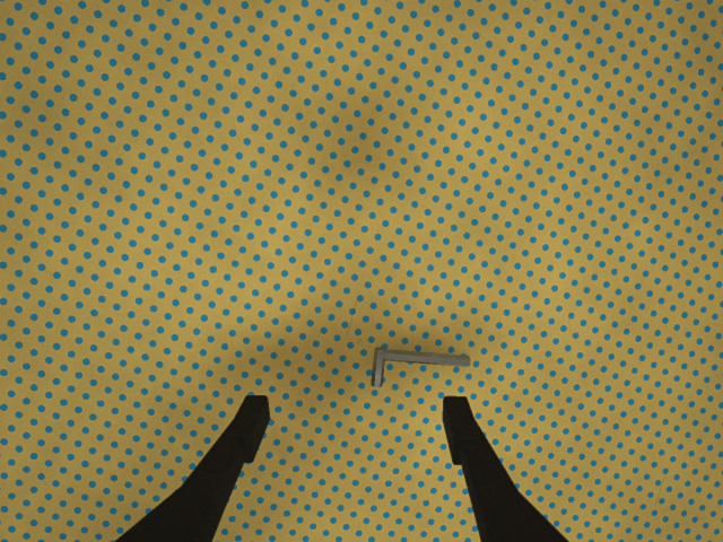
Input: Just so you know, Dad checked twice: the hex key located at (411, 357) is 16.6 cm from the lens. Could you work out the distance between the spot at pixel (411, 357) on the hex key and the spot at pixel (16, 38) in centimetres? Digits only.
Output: 20.3
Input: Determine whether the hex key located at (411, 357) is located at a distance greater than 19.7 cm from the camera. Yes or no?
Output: No.
